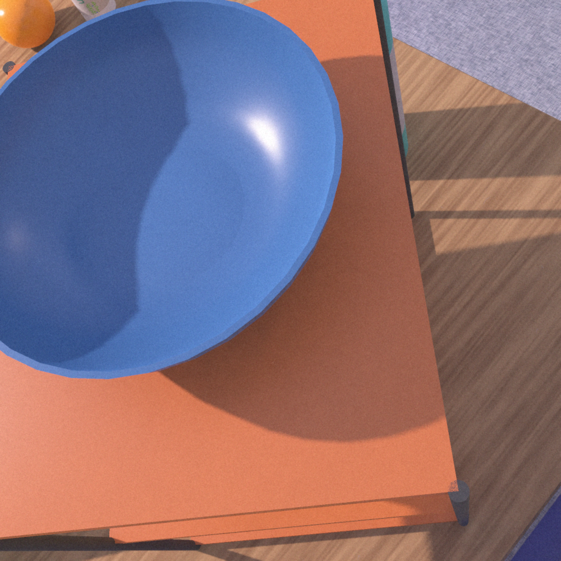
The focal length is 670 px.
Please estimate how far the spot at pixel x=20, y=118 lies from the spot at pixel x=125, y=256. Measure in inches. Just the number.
3.5

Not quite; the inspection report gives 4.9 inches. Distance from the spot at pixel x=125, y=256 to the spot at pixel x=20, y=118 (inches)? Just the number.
4.9

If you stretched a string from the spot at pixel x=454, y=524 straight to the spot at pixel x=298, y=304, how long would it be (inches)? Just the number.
17

